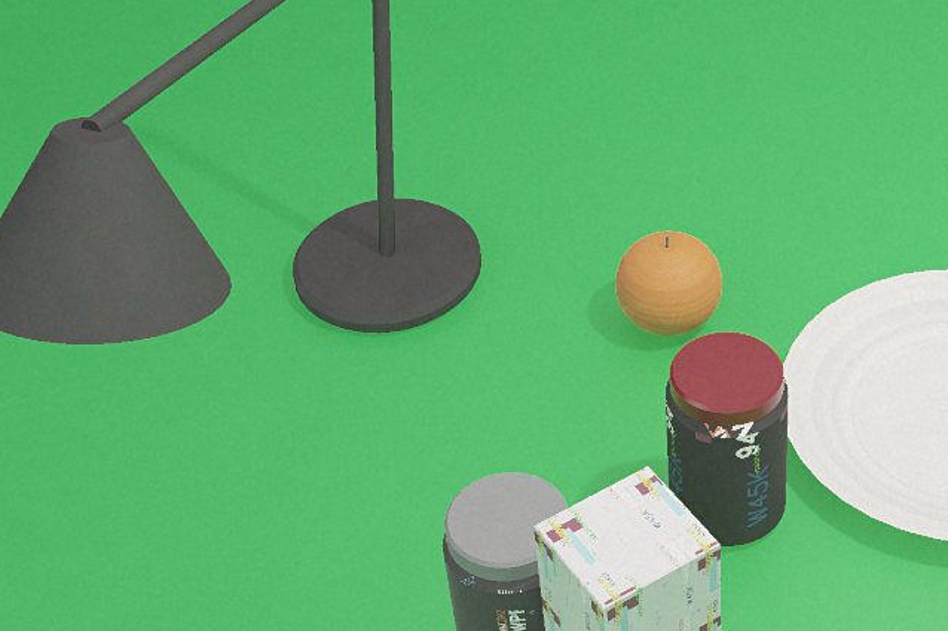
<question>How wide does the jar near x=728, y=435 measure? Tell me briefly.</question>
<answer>About 7 centimeters across.</answer>
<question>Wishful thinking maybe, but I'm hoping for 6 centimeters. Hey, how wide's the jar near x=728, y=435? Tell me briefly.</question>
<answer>My estimate is 7 centimeters.</answer>
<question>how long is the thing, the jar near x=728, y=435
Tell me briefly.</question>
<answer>It comes to about 14 centimeters.</answer>
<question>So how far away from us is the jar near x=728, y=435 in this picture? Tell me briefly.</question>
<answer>The jar near x=728, y=435 sits about 113 centimeters away.</answer>
